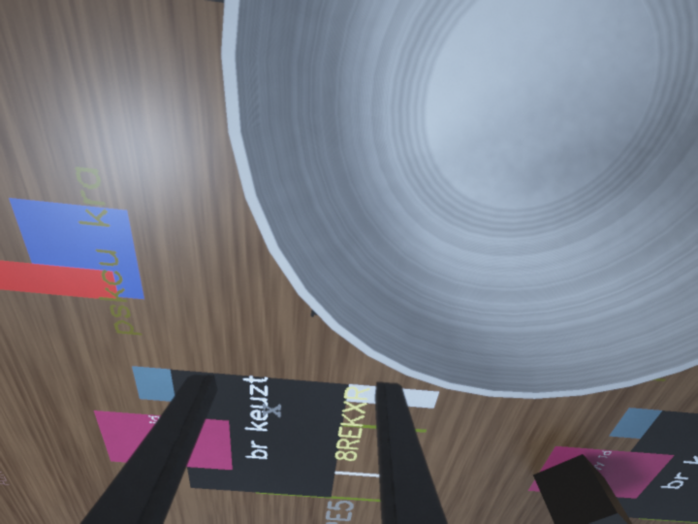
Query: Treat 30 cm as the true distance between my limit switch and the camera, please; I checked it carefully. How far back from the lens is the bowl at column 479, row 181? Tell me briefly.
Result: Depth: 14.3 cm.
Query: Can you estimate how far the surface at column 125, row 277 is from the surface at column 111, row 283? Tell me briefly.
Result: approx 0.8 cm
